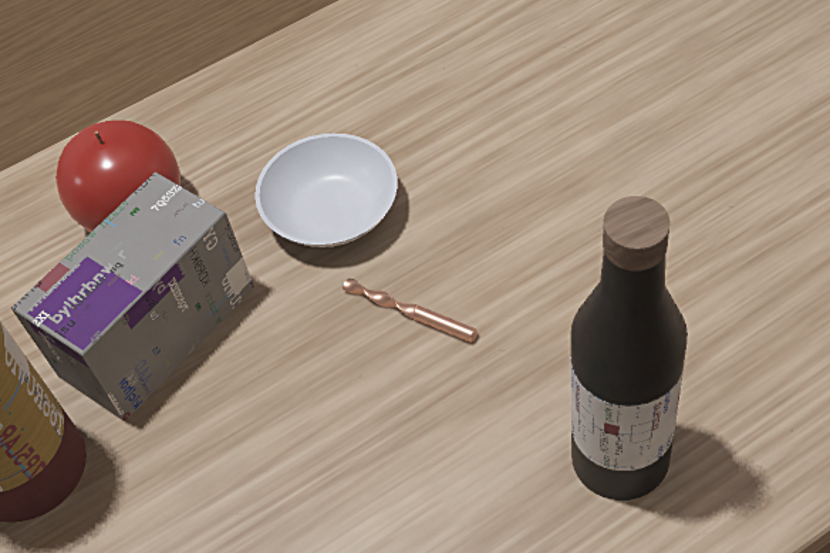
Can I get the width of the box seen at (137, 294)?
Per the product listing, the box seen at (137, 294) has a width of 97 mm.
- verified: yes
97 mm

